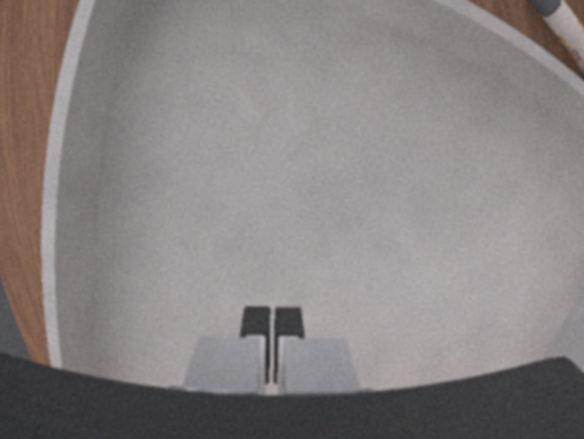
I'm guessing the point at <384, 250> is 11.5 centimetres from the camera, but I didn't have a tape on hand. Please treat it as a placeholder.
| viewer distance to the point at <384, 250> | 13.8 centimetres |
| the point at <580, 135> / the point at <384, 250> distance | 13.5 centimetres |
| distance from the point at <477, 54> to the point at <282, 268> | 12.1 centimetres |
